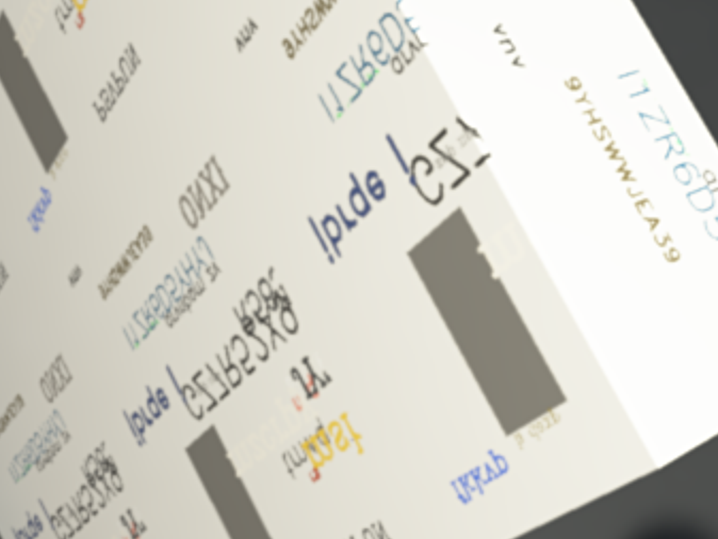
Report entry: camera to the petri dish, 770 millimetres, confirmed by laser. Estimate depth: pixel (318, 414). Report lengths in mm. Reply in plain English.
In camera coordinates, pixel (318, 414) has a depth of 280 millimetres.
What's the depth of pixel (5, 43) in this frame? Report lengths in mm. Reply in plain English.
The distance between the lens and pixel (5, 43) is 341 millimetres.
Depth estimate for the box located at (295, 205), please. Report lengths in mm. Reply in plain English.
The camera sees the box located at (295, 205) at a depth of 264 millimetres.
